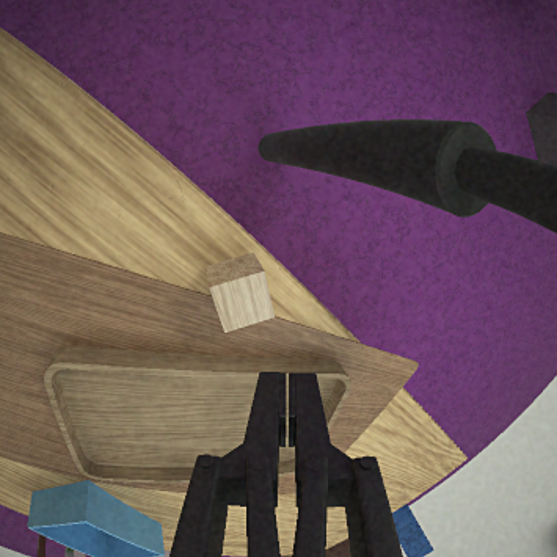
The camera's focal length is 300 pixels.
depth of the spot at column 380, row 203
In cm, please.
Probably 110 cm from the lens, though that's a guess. 99.7 cm.
